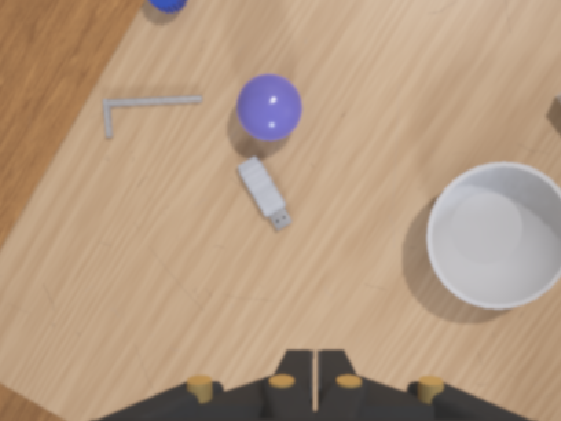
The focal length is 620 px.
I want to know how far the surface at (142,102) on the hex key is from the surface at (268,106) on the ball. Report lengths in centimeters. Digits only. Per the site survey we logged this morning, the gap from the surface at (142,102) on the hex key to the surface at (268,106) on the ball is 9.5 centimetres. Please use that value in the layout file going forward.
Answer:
9.5
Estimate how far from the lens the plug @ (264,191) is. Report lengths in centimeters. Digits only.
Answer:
42.1
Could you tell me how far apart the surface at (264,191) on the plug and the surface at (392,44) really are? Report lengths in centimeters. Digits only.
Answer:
13.1
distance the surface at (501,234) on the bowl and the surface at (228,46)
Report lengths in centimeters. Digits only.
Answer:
22.6
